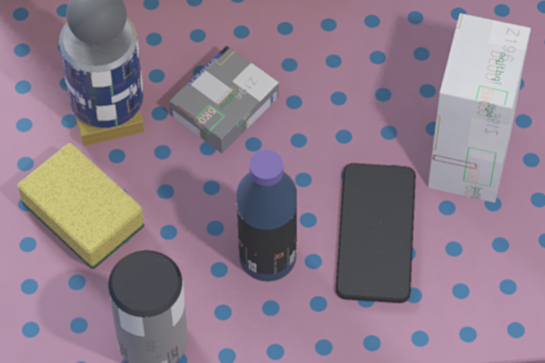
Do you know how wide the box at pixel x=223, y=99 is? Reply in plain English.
It's about 0.09 m across.
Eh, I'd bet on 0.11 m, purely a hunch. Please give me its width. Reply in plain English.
Close to 0.09 m.
